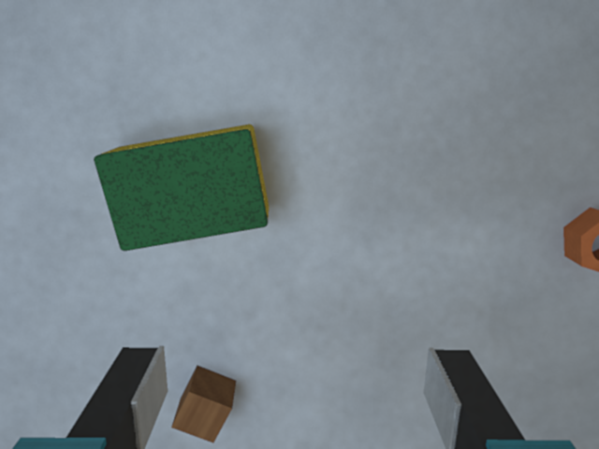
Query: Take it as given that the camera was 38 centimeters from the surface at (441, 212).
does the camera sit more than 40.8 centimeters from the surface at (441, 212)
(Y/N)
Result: N.
